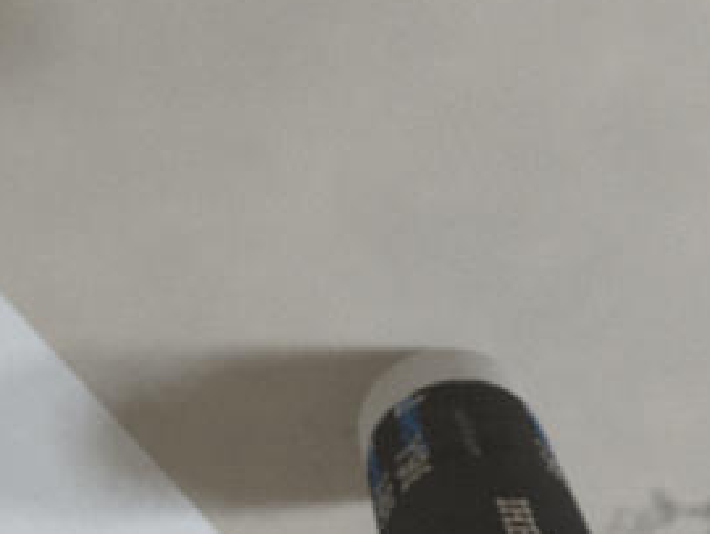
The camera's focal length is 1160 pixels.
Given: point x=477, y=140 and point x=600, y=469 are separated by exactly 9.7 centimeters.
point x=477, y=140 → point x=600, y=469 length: 9.7 centimeters.
